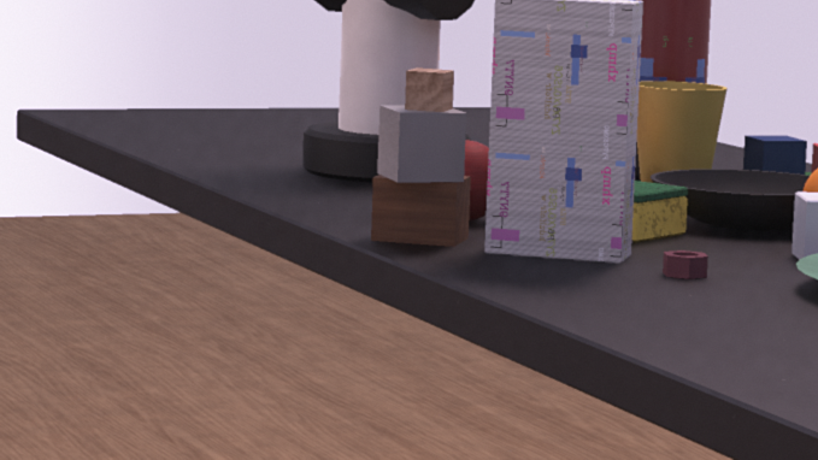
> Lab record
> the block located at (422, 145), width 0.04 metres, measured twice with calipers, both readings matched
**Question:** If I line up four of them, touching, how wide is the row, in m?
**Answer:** 0.16 metres

